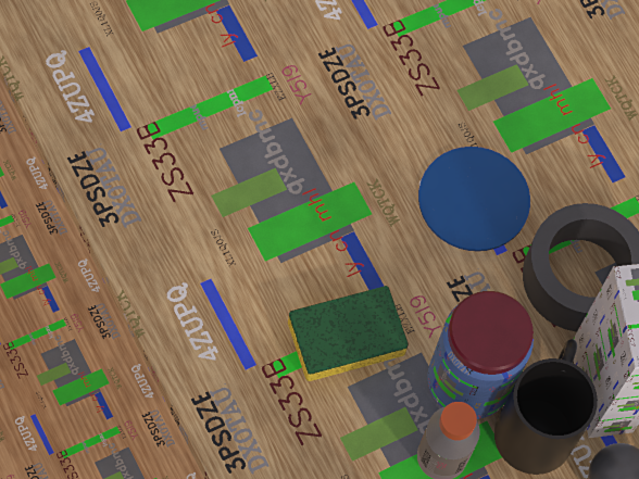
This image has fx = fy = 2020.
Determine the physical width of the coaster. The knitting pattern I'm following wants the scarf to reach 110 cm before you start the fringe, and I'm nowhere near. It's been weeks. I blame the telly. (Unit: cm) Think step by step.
Depth ≈ 187.7 cm
Edge pixels: (418, 198), (529, 198)
Apparent size = 529 − 418 = 111 px
Real size = depth × apparent size ÷ focal length = 187.7 × 111 ÷ 2020 = 10.3 cm
